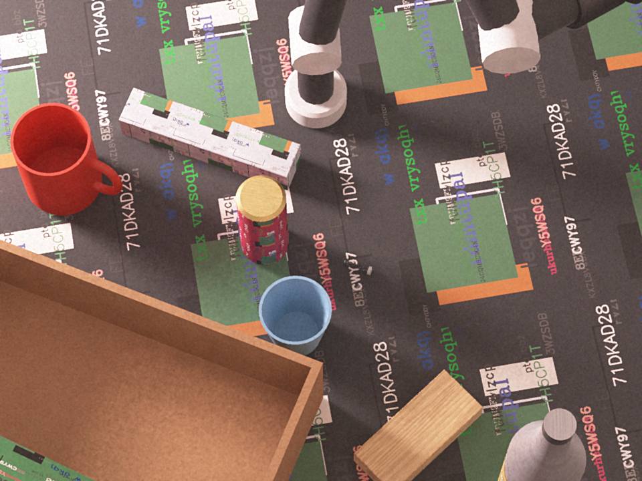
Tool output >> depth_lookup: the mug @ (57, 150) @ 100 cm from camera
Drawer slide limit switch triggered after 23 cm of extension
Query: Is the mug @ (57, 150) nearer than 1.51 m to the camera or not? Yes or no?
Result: Yes
